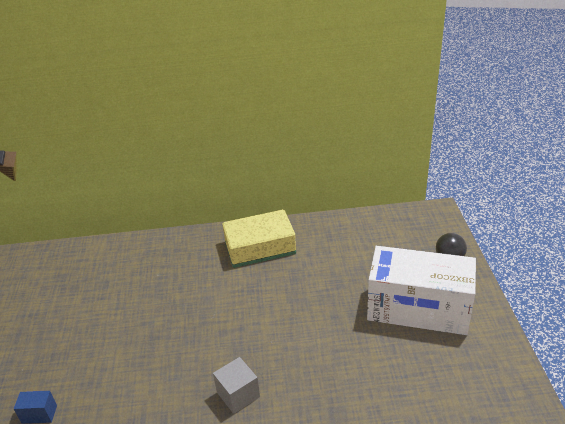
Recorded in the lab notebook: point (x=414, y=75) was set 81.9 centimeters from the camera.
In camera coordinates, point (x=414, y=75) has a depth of 81.9 centimeters.
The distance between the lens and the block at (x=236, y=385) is 54.7 centimeters.
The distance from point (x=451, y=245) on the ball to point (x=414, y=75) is 26.1 centimeters.
